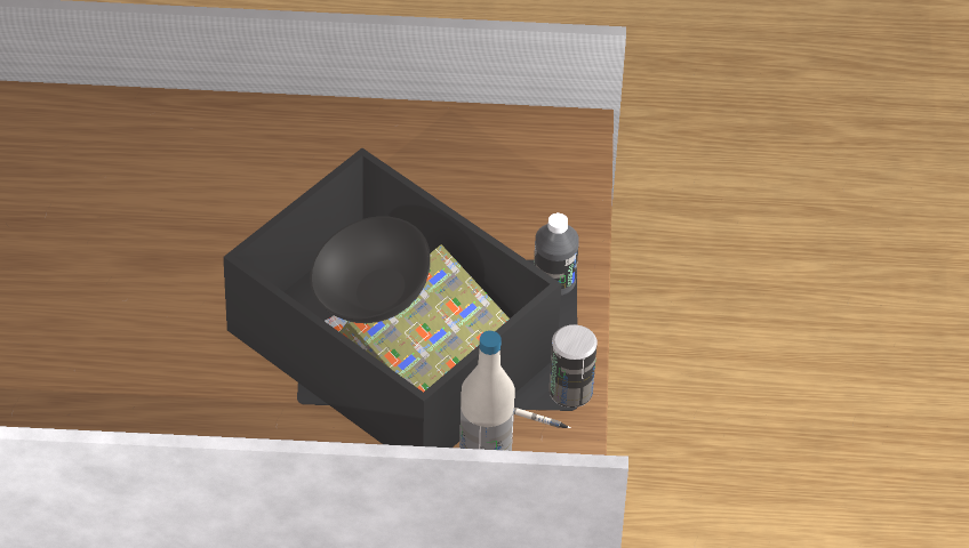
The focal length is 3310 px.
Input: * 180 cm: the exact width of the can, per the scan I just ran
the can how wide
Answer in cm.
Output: That 180 cm doesn't fit this picture. I'd estimate 6 cm.
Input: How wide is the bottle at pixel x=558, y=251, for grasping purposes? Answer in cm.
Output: ~6 cm
